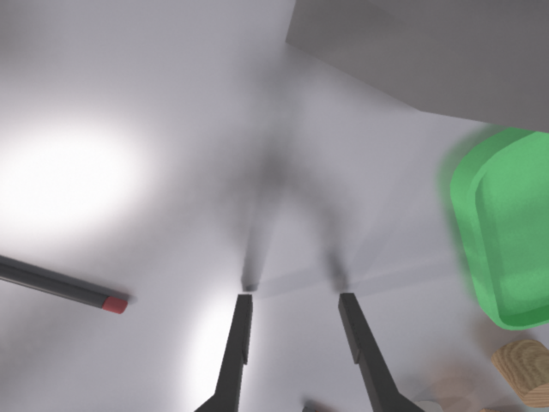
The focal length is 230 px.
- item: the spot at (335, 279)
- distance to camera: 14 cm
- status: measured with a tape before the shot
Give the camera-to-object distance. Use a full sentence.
In camera coordinates, the spot at (335, 279) has a depth of 14 cm.
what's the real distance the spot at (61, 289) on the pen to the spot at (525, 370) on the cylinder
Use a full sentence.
The straight-line distance between the spot at (61, 289) on the pen and the spot at (525, 370) on the cylinder is 30 cm.
